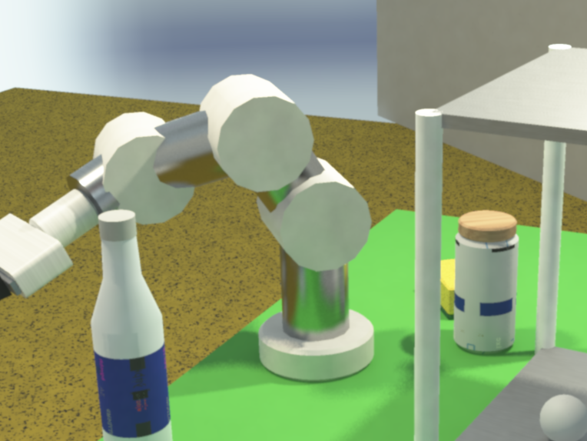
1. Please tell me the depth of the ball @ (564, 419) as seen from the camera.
97.2 centimetres
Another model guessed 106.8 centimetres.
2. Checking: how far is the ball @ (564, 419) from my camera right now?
97.2 centimetres
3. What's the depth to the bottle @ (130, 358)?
95.1 centimetres
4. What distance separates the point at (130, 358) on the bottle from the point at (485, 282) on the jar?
39.7 centimetres
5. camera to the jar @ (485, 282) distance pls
116 centimetres
